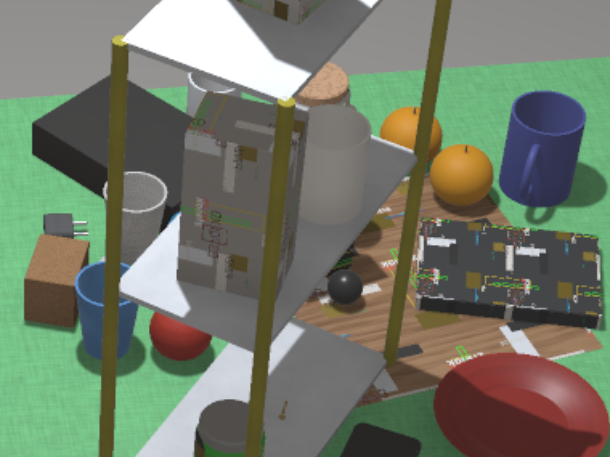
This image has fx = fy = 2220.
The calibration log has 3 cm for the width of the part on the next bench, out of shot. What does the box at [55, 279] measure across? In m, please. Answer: Approximately 0.05m
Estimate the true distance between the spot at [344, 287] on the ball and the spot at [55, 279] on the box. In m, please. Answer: Approximately 0.32m
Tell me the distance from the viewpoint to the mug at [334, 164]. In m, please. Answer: Approximately 2.08m
